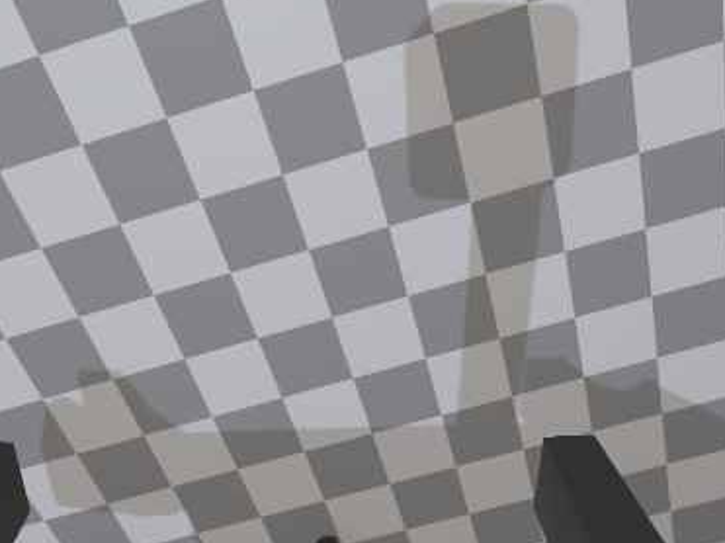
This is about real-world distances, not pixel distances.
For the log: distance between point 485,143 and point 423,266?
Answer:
3.2 centimetres
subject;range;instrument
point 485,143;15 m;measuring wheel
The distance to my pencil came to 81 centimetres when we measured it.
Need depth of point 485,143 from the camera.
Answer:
Roughly 15.1 centimetres. The 15 m figure must have the wrong number or unit.
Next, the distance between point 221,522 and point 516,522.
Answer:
8.8 centimetres
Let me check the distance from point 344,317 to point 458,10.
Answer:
7.5 centimetres
